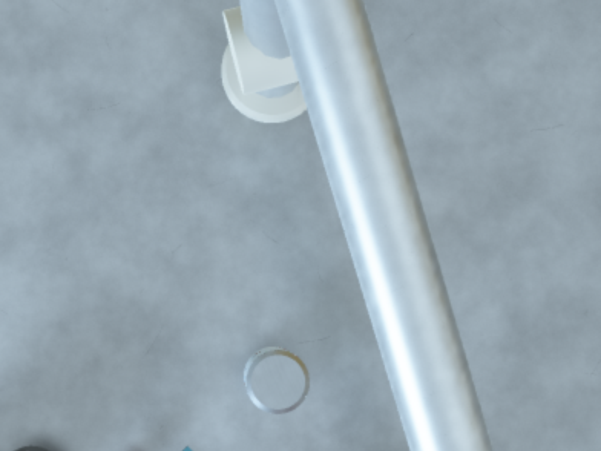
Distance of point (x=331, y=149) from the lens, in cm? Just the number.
111.3
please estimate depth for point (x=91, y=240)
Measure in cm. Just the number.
159.8
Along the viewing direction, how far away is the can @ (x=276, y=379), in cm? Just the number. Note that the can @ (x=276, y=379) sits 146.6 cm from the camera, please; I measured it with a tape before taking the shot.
146.6
